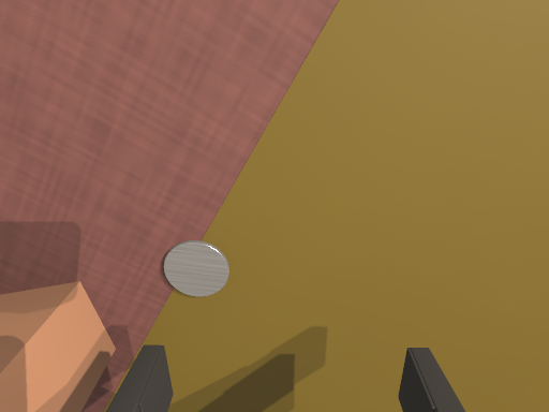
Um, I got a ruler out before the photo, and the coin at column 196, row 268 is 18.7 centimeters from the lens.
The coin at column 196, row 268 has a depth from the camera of 18.7 centimeters.
